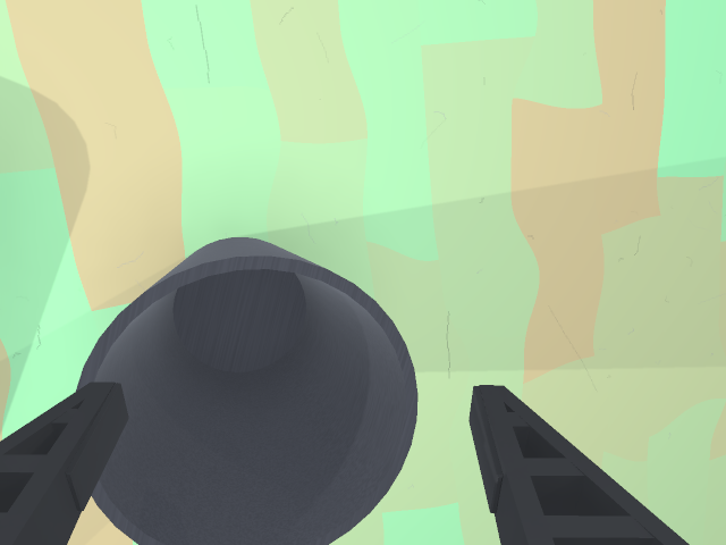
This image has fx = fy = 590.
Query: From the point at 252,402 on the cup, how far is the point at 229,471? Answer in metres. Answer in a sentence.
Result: The direct distance between the point at 252,402 on the cup and the point at 229,471 works out to 0.038 m.
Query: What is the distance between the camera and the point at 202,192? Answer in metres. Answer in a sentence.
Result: The depth of the point at 202,192 is 0.214 m.
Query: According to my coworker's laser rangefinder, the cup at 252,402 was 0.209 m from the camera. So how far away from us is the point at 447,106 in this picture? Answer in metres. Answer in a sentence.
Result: The camera is separated from the point at 447,106 by 0.228 m.
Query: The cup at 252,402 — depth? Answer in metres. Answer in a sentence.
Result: Relative to the camera, the cup at 252,402 sits at a depth of 0.209 m.
